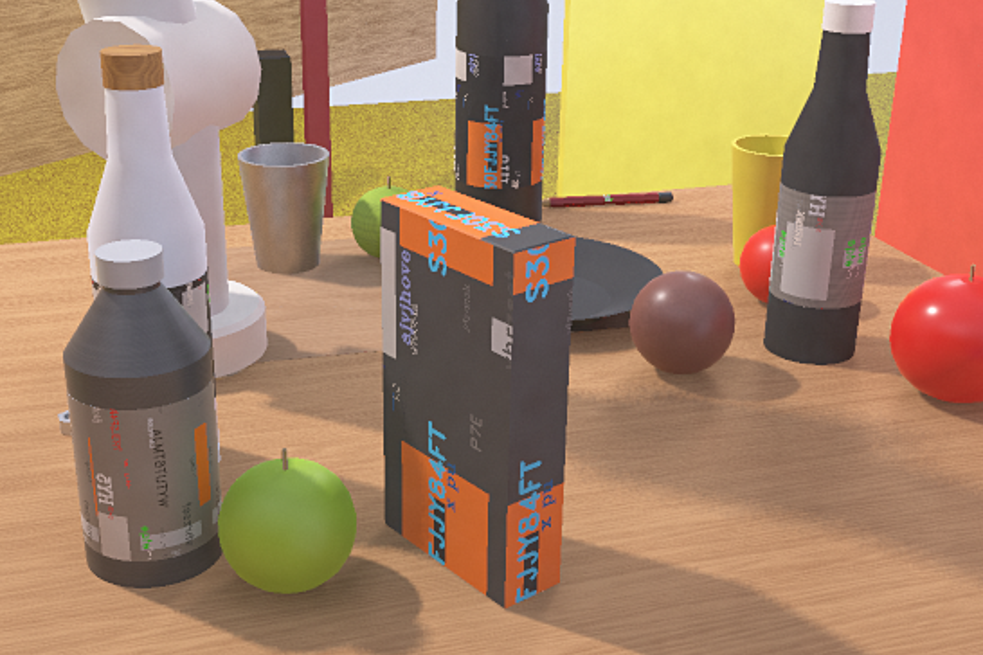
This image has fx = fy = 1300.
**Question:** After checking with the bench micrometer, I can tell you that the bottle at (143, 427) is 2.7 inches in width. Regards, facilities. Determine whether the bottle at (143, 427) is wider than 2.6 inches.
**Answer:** yes

